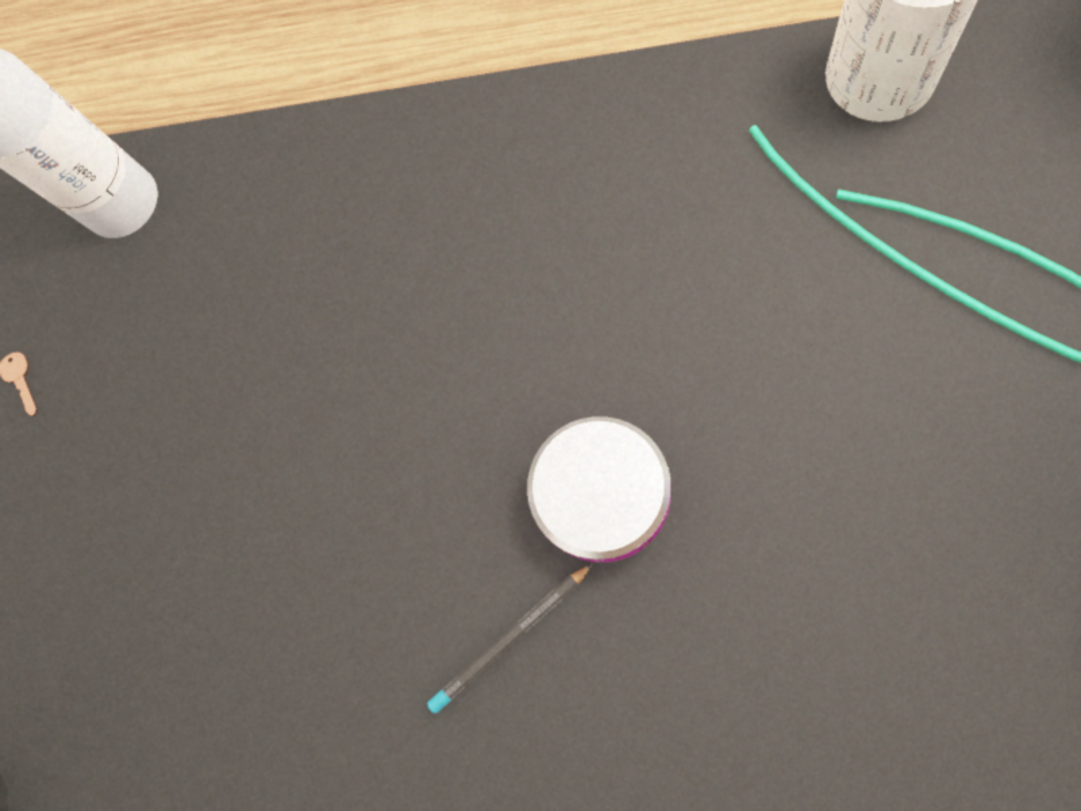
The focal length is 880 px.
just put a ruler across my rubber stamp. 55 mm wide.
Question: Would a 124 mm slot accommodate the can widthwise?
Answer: Yep.

